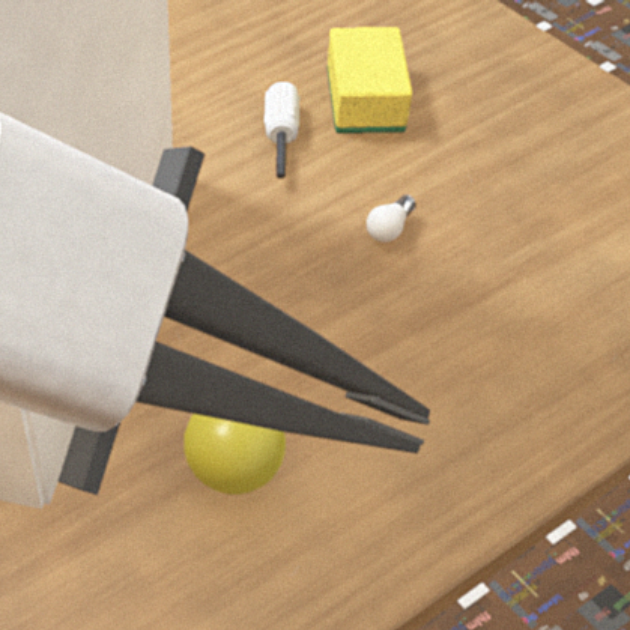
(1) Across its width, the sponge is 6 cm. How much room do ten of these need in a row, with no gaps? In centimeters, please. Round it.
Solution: 60 cm
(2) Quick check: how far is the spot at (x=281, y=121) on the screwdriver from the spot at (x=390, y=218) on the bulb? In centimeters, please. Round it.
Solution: 13 cm
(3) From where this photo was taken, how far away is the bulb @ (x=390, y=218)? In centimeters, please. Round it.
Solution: 82 cm
